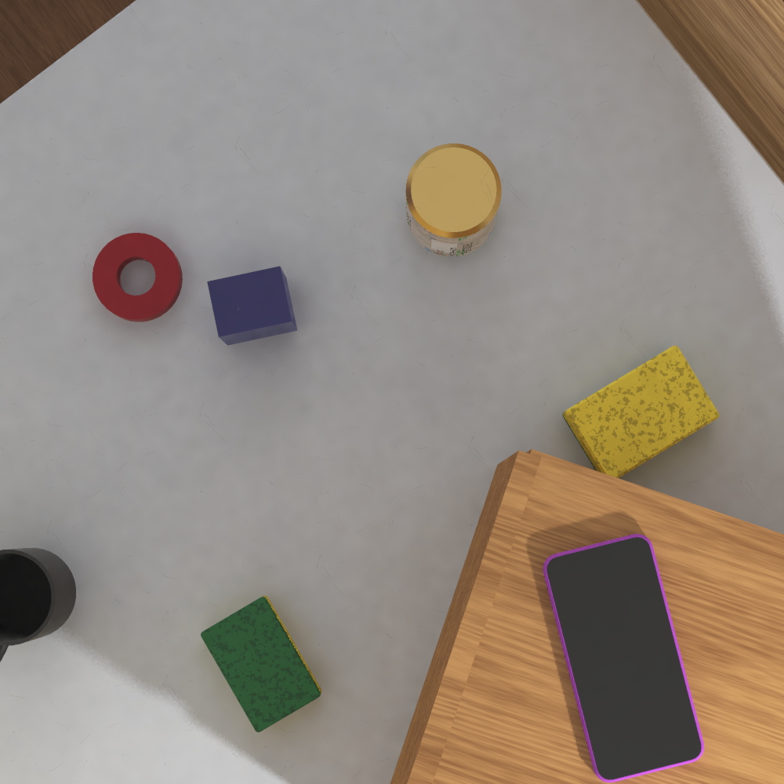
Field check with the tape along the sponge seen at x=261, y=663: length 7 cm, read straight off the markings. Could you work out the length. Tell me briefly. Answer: The overall length of the sponge seen at x=261, y=663 works out to 7 cm.
